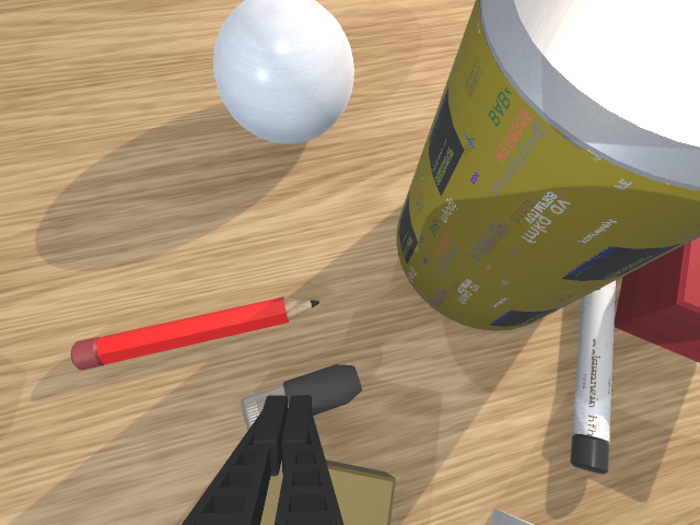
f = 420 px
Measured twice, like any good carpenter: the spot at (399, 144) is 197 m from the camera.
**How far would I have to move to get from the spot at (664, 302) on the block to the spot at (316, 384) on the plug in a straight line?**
Approx. 123 mm

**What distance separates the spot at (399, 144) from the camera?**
I think there's been a mix-up: it looks like 197 mm, not 197 m.

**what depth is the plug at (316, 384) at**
Approx. 142 mm

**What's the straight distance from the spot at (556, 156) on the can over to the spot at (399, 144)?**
Approx. 128 mm

